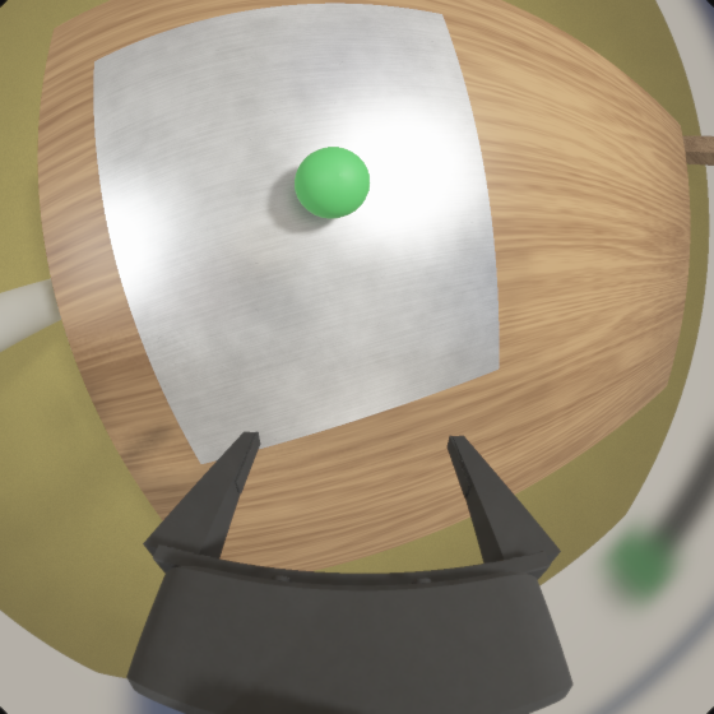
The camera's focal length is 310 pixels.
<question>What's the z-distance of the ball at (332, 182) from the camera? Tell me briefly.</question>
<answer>The depth of the ball at (332, 182) is 18.3 centimetres.</answer>
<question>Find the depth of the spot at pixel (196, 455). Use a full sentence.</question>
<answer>Seen from the camera, the spot at pixel (196, 455) lies at a depth of 28.2 centimetres.</answer>
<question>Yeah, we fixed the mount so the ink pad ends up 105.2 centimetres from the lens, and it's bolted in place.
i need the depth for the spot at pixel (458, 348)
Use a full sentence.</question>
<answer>The camera sees the spot at pixel (458, 348) at a depth of 32.4 centimetres.</answer>
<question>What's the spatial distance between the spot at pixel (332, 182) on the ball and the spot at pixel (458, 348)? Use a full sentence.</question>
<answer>The segment joining the spot at pixel (332, 182) on the ball and the spot at pixel (458, 348) has a length of 21.6 centimetres.</answer>
